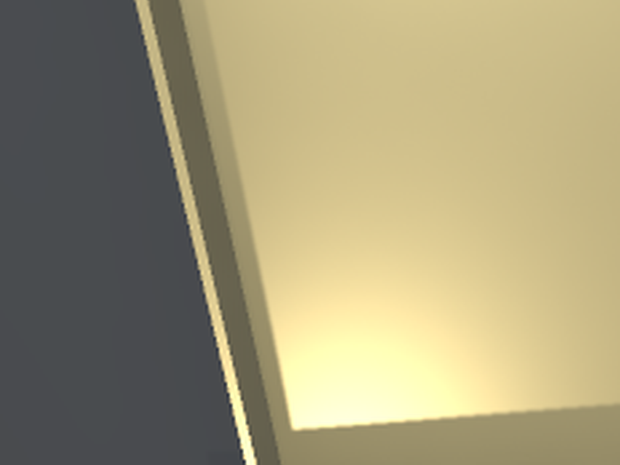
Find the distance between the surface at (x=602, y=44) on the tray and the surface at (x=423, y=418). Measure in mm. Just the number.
96
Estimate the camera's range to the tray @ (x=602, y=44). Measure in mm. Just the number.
160
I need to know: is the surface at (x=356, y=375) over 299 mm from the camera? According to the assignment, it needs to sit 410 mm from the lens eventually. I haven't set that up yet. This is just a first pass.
No
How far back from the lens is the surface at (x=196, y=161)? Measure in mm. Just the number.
170
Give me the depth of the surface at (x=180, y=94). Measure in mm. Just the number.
164
